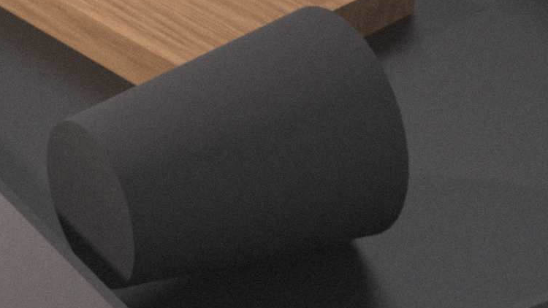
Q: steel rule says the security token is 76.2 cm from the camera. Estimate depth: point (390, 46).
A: The distance between the lens and point (390, 46) is 106.2 cm.
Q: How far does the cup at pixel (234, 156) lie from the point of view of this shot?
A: The z-distance from the camera to the cup at pixel (234, 156) is 85.9 cm.
